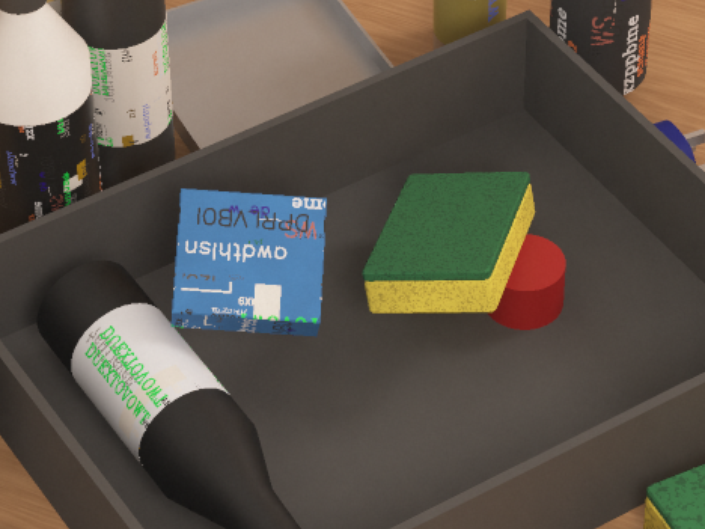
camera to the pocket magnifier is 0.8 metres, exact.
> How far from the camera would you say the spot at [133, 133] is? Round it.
1.7 metres
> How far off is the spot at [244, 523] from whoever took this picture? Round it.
1.5 metres
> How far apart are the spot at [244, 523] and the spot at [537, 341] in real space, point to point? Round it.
0.2 metres
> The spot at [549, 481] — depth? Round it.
1.5 metres
